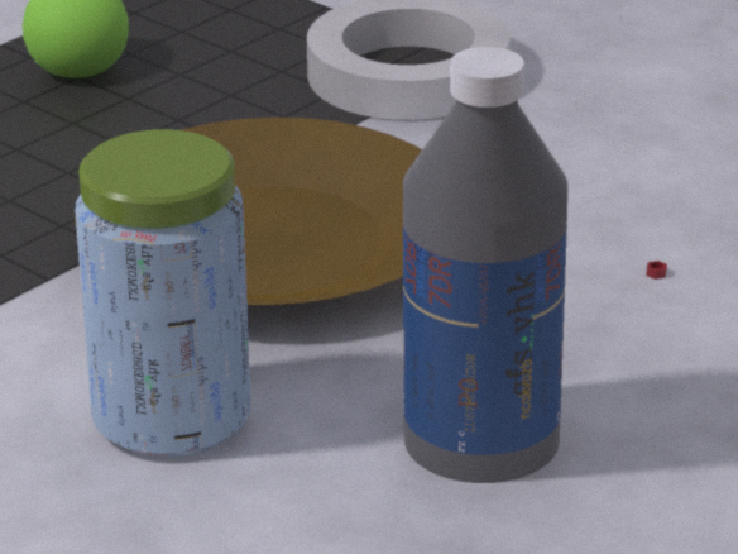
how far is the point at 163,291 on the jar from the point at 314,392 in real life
12.2 centimeters
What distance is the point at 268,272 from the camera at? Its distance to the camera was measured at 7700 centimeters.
About 125.3 centimeters, going by the photo. Is 7700 centimeters a typo?
